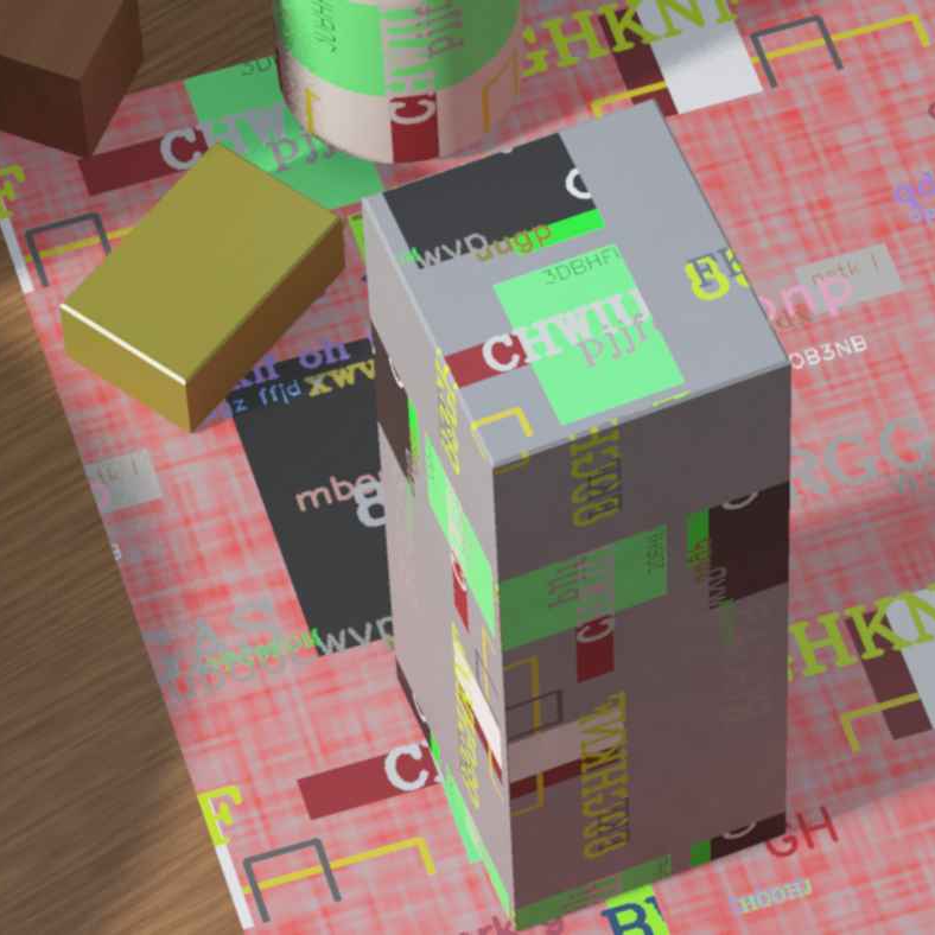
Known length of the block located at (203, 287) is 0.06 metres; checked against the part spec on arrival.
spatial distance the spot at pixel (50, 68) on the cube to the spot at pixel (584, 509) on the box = 0.27 metres
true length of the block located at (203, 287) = 0.06 metres
